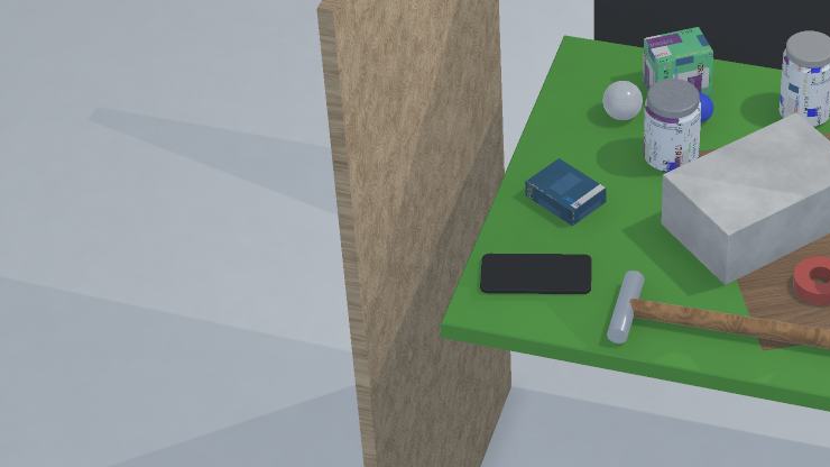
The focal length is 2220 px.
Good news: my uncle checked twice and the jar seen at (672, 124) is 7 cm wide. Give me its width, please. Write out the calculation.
True size = 7.0 cm (your figure)
So the width is 7.0 cm.
